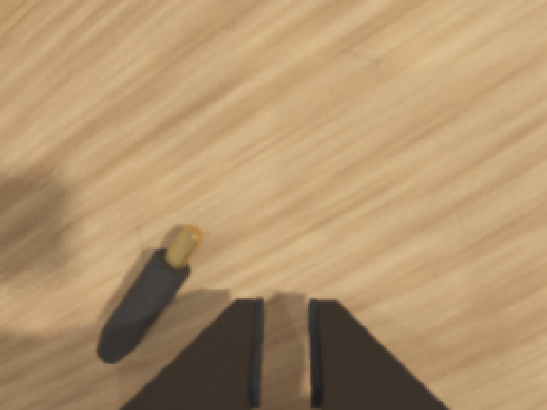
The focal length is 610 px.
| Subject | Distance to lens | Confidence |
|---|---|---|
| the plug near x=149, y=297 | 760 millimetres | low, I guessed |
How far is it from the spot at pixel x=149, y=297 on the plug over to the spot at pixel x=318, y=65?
It's about 68 millimetres.
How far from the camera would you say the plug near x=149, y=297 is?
I'd estimate 145 millimetres.
